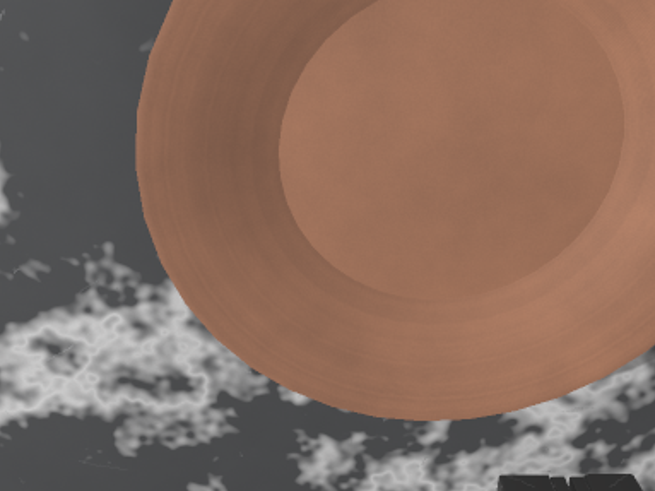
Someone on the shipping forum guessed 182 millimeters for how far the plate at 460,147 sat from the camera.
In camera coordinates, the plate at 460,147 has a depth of 249 millimeters.
